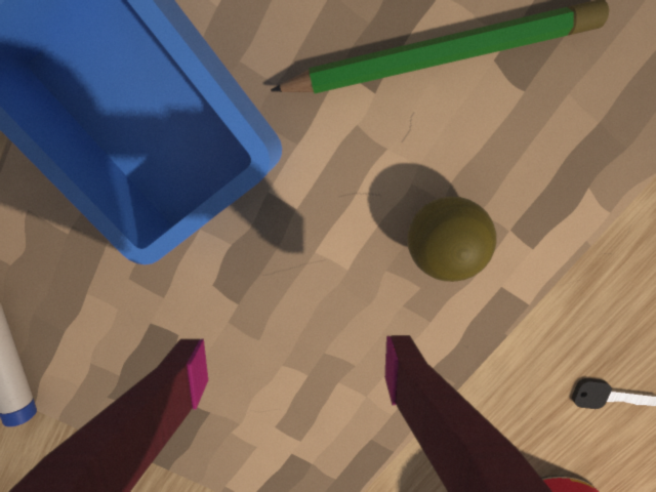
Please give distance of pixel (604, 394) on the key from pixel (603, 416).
2.1 centimetres

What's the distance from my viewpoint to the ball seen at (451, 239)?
16.7 centimetres

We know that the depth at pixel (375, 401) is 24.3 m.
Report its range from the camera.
24.3 m can't be right. It looks like about 24.3 centimetres.

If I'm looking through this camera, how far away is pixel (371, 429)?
25.1 centimetres

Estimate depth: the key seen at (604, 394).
23.6 centimetres

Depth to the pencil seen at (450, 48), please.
16.7 centimetres

